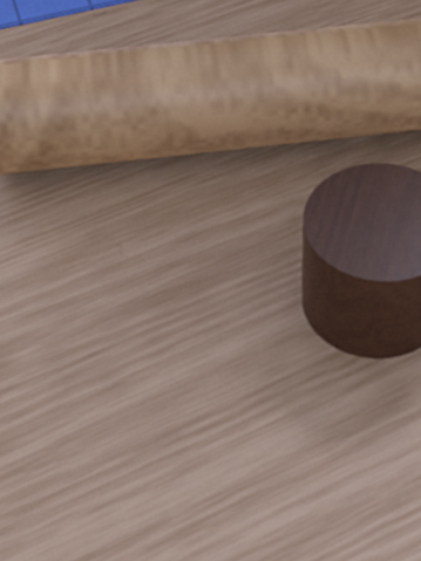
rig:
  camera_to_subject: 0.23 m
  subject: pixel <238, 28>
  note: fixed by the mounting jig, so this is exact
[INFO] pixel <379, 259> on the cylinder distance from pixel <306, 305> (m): 0.02
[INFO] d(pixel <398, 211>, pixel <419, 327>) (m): 0.02
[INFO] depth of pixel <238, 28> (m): 0.23
